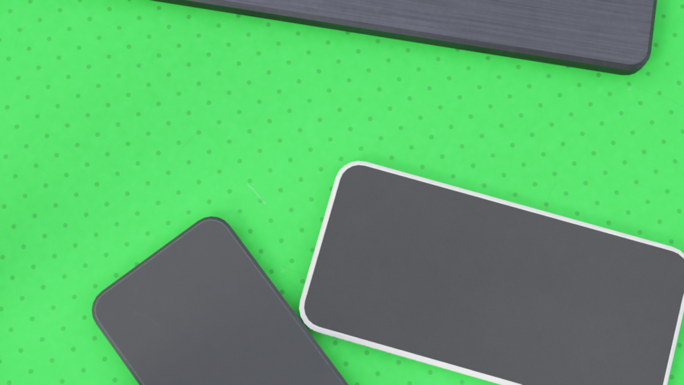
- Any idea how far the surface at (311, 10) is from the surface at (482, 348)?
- 0.162 meters
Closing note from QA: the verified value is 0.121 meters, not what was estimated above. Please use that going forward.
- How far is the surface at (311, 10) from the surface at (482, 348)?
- 0.121 meters
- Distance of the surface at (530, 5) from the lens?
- 0.367 meters
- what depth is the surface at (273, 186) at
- 0.364 meters
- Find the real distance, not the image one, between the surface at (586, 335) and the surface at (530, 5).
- 0.108 meters
